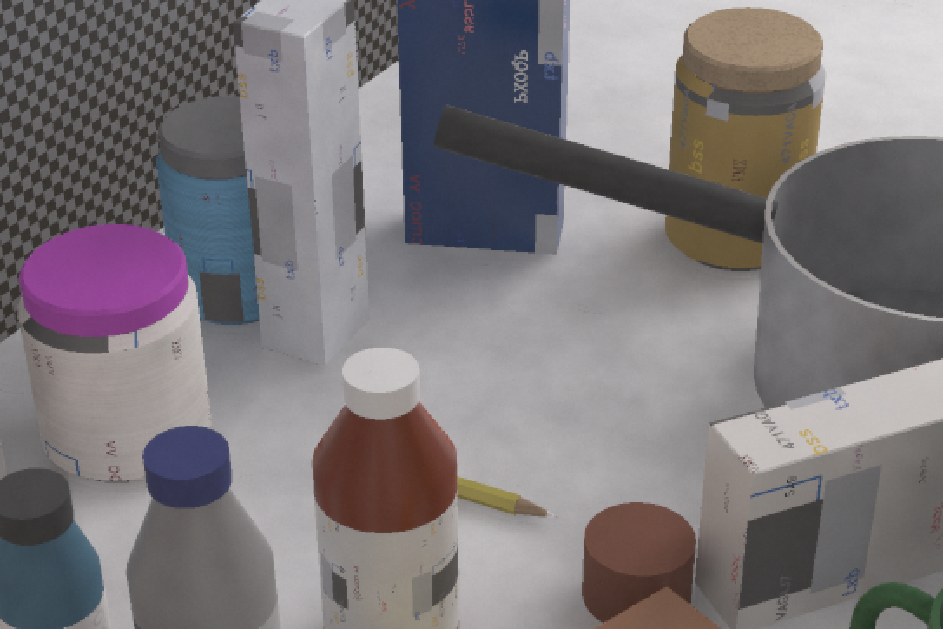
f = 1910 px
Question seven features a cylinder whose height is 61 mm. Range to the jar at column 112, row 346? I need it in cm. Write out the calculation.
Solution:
Actual size ≈ 8.0 cm
Endpoints: (28, 367), (200, 339)
Size in the image = √((200 - 28)² + (367 - 339)²) = 174 px
Depth = focal length · actual size / size in the image = 1910 · 8.0 / 174 = 87.8 cm
